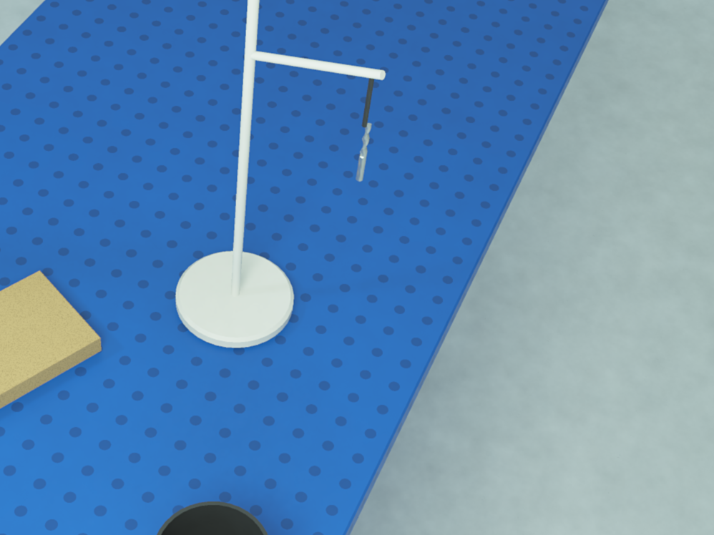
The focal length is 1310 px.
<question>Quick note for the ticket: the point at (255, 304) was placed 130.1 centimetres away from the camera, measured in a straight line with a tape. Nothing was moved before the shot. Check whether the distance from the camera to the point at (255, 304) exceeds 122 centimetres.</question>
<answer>yes</answer>
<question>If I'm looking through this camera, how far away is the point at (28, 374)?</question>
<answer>120.9 centimetres from the camera.</answer>
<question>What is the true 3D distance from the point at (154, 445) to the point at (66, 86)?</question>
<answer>Straight line: 49.4 centimetres.</answer>
